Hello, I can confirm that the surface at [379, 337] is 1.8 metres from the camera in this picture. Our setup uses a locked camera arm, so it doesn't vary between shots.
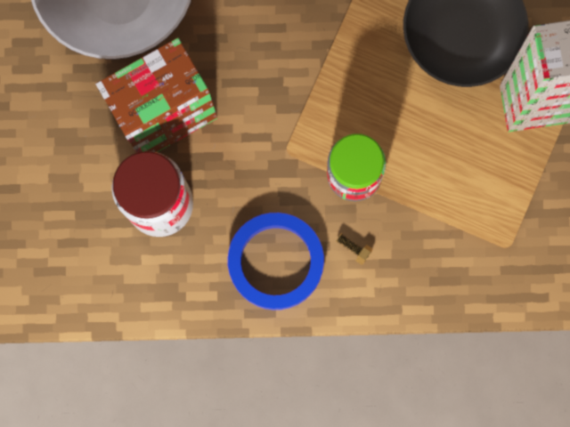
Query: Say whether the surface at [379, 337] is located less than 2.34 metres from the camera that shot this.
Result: yes
